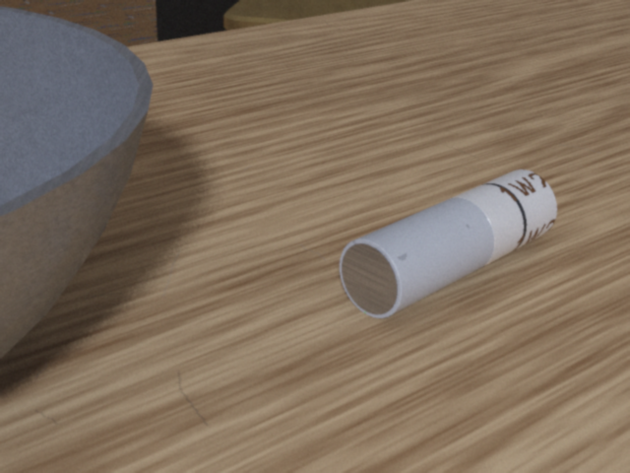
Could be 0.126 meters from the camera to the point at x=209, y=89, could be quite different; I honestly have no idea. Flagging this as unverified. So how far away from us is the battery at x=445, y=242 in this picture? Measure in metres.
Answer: About 0.244 meters
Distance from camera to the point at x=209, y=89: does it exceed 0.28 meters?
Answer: Yes
